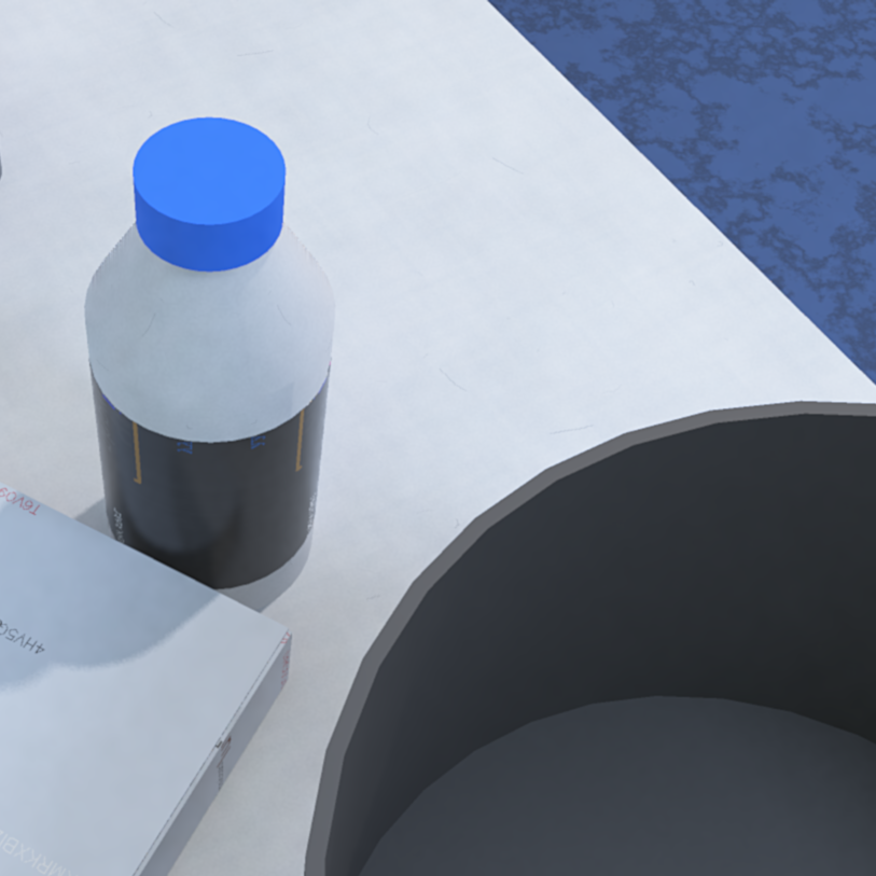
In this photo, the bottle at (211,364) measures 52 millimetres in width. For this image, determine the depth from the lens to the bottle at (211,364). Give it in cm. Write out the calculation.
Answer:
Physical size ≈ 5.2 cm (from the question)
Edges: (89, 349), (329, 372)
Size in pixels = √((329 − 89)² + (372 − 349)²) = 241 px
Focal length ≈ 1440 px
Depth = focal length × physical size / size in pixels = 1440 × 5.2 / 241 = 31.1 cm
